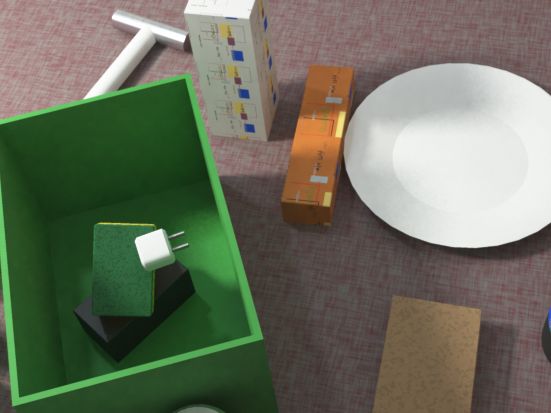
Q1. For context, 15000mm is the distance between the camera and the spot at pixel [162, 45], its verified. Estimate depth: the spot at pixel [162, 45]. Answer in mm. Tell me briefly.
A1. It looks closer to 1114mm, so I'd double-check that 15000mm.

